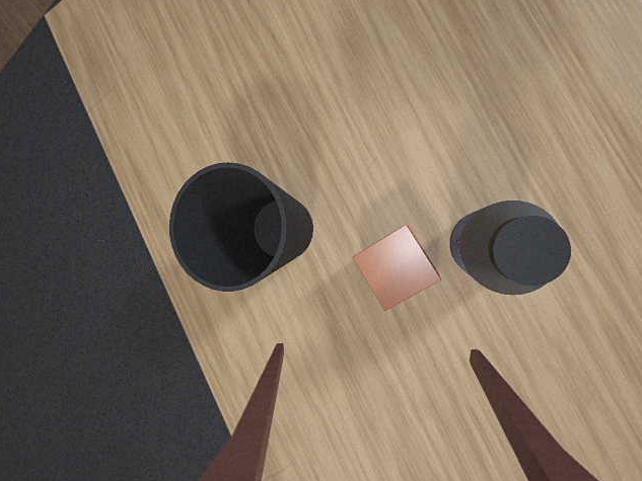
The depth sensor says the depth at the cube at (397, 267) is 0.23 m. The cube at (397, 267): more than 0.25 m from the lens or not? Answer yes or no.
no
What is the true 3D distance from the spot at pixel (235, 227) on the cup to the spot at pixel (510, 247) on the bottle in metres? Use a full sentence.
Taking depth into account, the spot at pixel (235, 227) on the cup and the spot at pixel (510, 247) on the bottle are 0.177 m apart.
